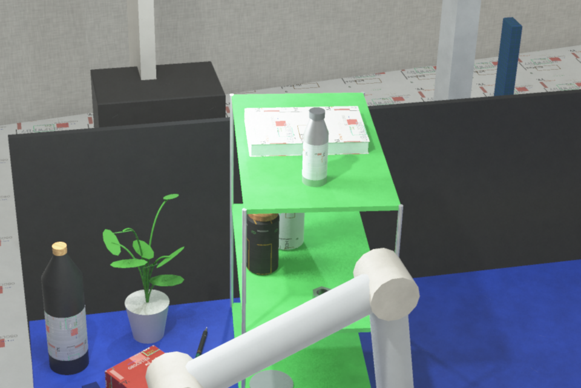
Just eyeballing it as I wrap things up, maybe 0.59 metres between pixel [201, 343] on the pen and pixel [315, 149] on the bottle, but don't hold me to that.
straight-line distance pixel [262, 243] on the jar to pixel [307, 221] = 0.26 metres
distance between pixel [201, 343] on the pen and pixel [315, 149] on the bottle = 0.72 metres
